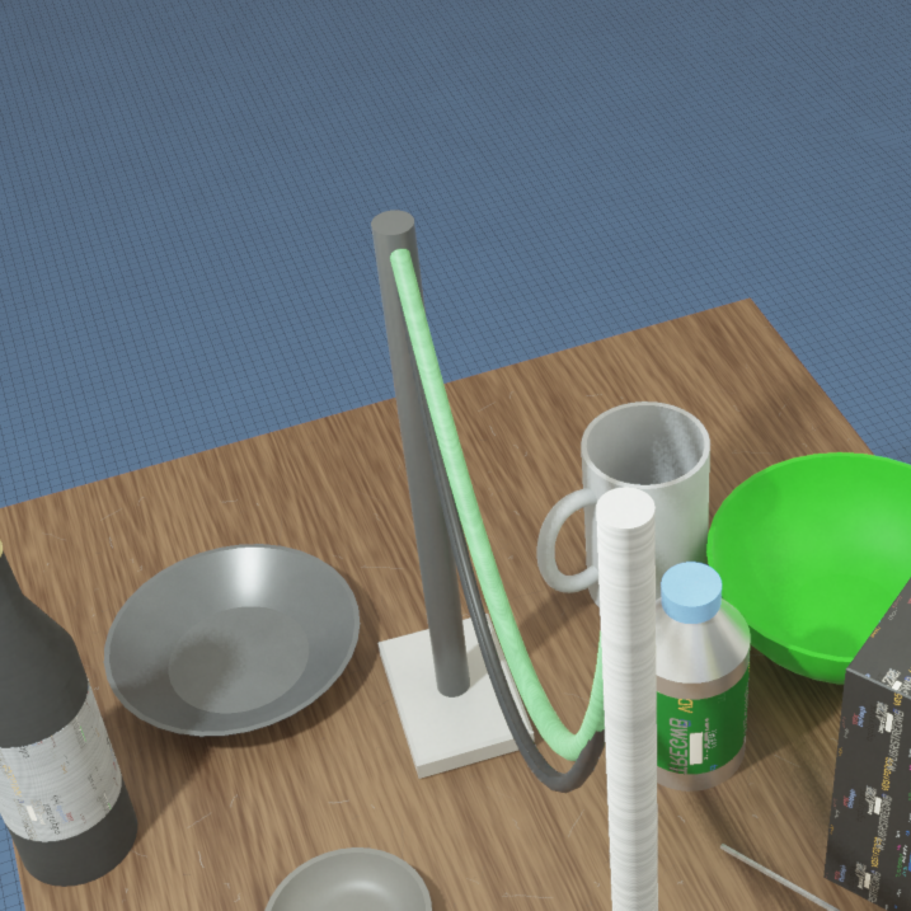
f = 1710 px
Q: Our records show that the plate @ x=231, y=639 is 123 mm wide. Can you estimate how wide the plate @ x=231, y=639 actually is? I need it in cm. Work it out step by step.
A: True size = 12.3 cm (given)
So the width is 12.3 cm.
